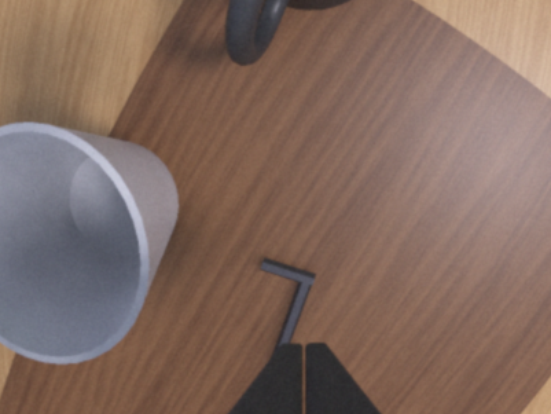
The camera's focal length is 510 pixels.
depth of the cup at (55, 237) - 238 millimetres
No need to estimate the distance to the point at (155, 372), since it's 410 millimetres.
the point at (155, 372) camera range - 410 millimetres
